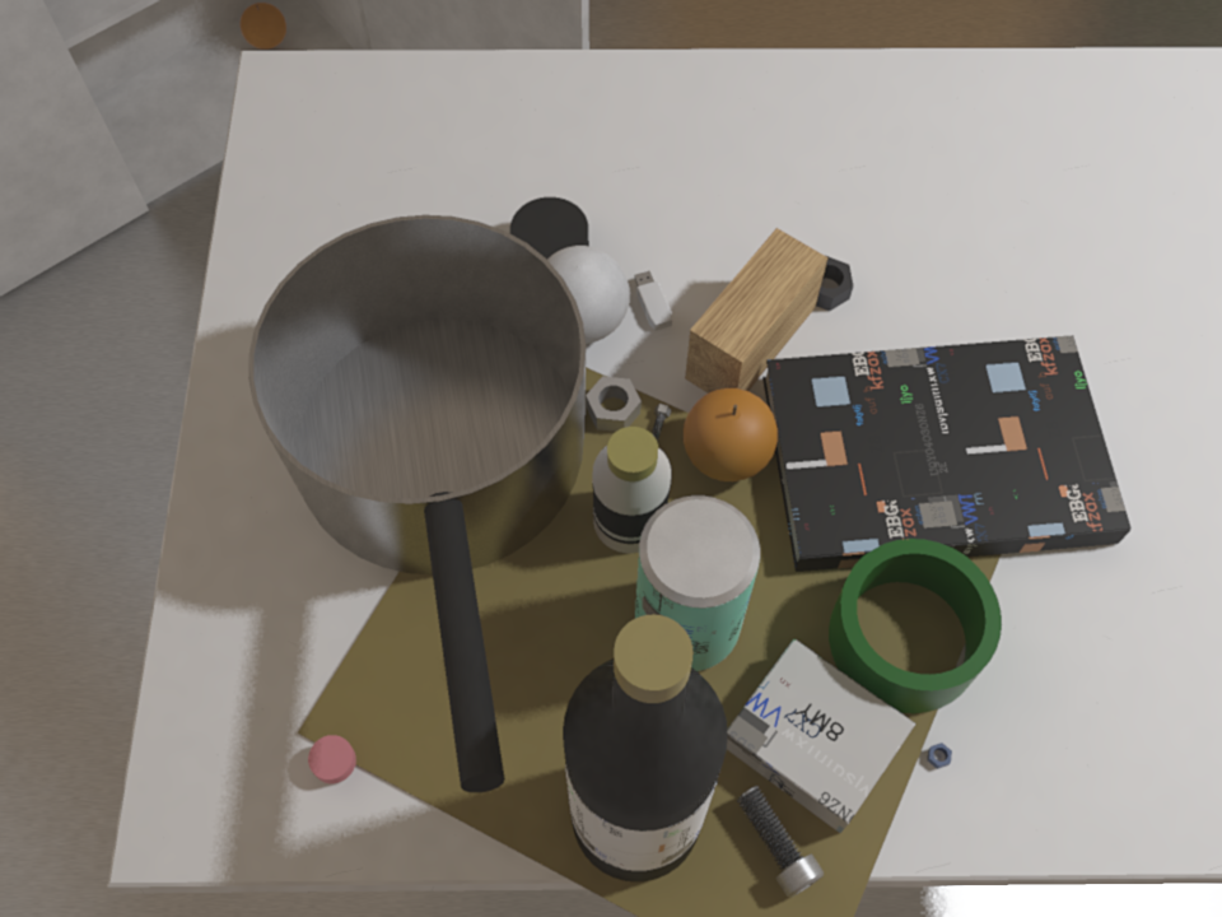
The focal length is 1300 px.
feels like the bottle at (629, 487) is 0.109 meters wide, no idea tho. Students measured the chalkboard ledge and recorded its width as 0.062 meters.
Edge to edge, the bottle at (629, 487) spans 0.045 meters.
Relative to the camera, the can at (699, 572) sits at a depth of 0.701 meters.
